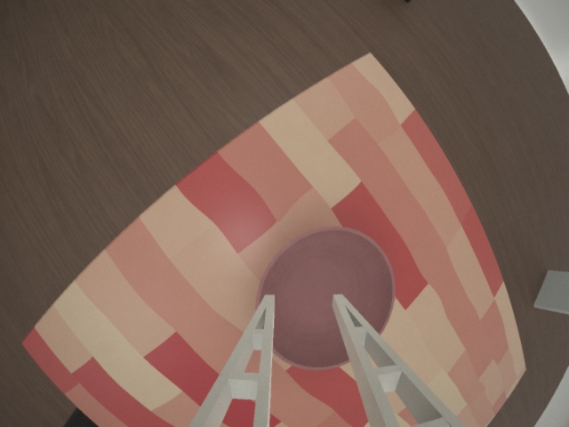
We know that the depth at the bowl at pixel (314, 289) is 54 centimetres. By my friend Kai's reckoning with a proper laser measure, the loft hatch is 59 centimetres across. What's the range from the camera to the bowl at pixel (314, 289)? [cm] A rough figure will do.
The depth is 54 centimetres.
